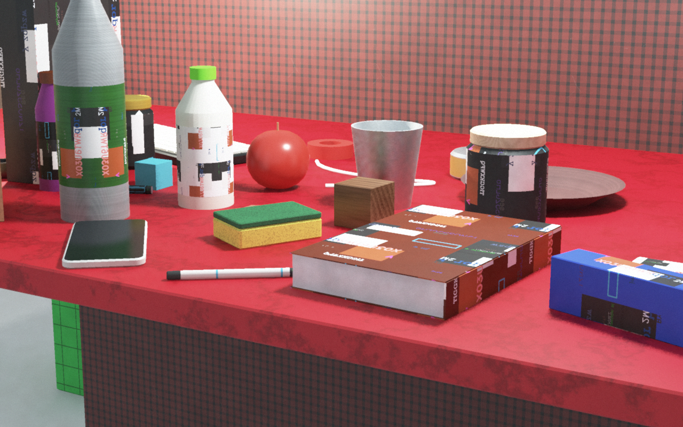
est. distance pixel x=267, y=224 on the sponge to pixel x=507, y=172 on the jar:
0.256 m
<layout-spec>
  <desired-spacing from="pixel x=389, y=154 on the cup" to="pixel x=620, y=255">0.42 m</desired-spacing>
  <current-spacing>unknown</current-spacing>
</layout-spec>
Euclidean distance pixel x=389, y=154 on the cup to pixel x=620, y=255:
0.293 m
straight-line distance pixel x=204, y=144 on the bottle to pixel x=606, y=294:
0.546 m
